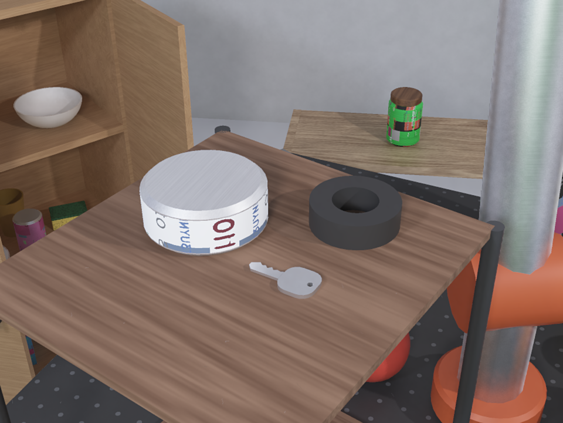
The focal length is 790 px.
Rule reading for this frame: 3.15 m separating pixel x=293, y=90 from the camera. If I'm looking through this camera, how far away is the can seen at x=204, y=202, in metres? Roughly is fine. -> 0.51 m.
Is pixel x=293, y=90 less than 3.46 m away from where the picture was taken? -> Yes.
